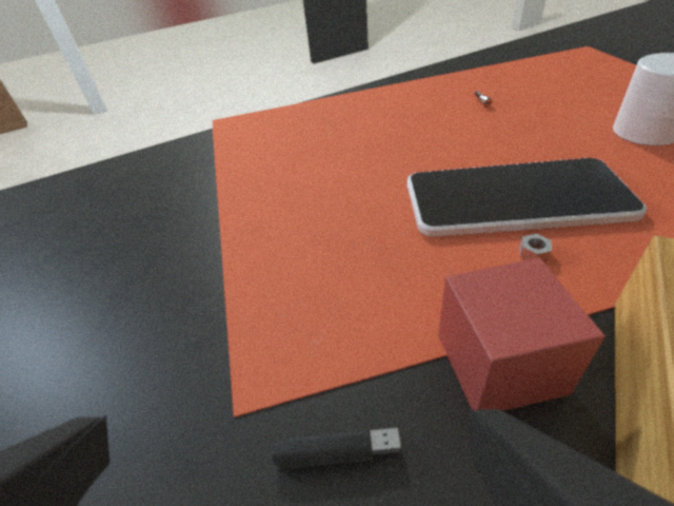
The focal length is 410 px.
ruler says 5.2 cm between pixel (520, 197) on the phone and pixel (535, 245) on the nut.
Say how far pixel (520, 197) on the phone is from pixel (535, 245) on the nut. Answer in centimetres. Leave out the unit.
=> 5.2
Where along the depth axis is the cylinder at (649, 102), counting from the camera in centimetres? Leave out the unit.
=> 37.5
